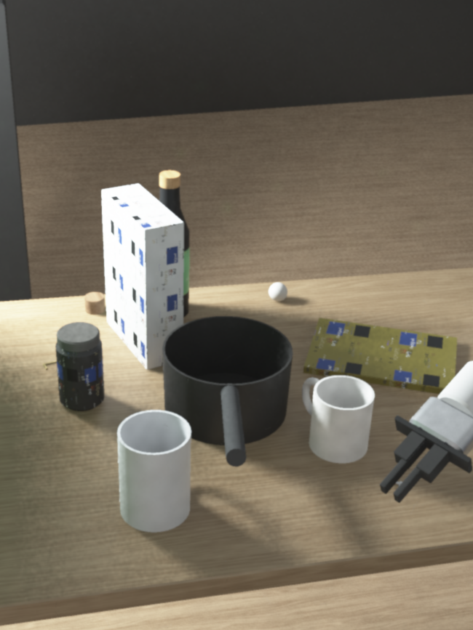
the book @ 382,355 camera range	1.37m.
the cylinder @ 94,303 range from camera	1.46m.
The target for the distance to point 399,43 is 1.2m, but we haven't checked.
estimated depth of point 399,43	4.97m.
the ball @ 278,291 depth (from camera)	1.51m.
